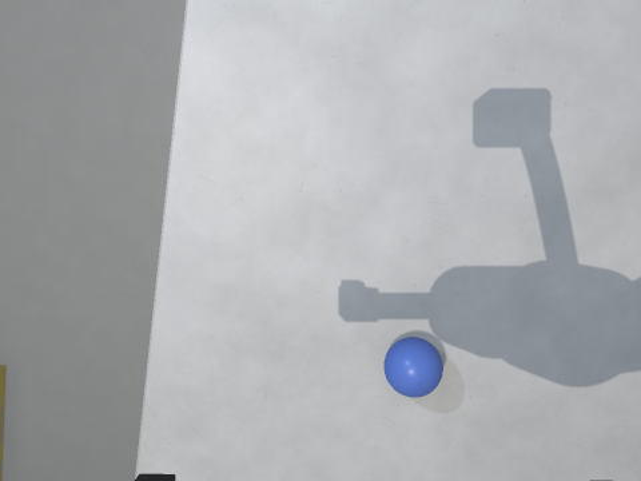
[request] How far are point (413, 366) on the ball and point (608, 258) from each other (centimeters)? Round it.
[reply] 17cm
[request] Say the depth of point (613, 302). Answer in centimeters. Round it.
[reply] 36cm
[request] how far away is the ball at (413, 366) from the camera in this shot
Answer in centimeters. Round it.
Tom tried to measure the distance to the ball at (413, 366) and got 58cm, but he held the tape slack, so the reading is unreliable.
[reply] 33cm
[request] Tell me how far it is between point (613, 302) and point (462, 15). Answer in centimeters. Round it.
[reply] 24cm
